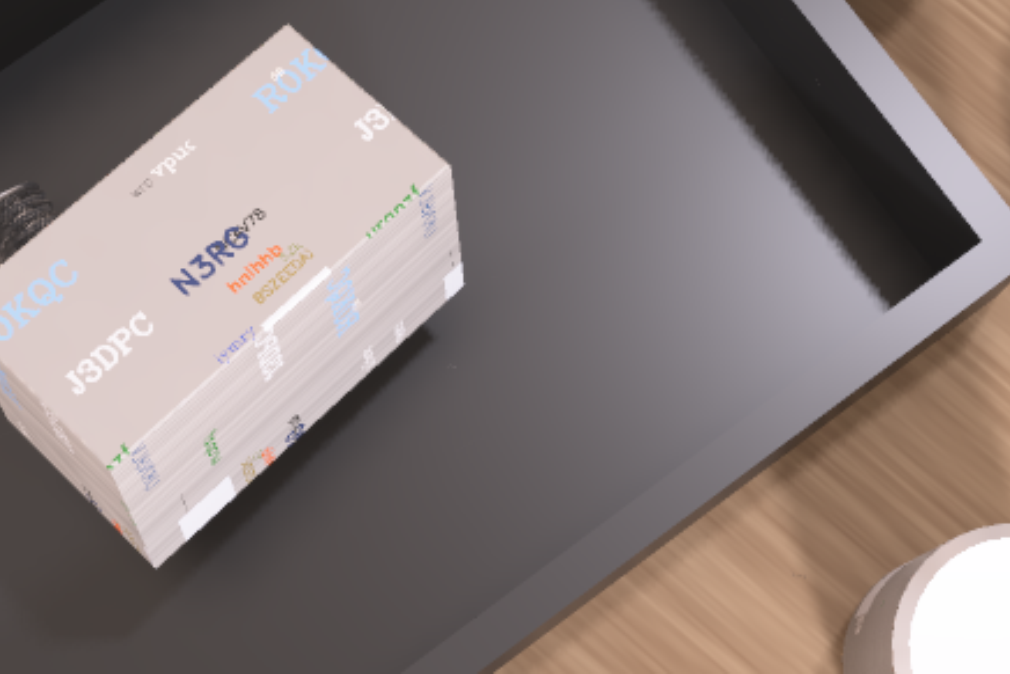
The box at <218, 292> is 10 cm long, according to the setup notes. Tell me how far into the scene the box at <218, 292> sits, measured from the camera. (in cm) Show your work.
Physical size ~ 10.0 cm (given)
Edge pixels: (40, 450), (398, 120)
Size in pixels = sqrt((398 - 40)**2 + (450 - 120)**2) = 487 px
Focal length ~ 2520 px
Depth = focal length * physical size / size in pixels = 2520 * 10.0 / 487 = 51.7 cm
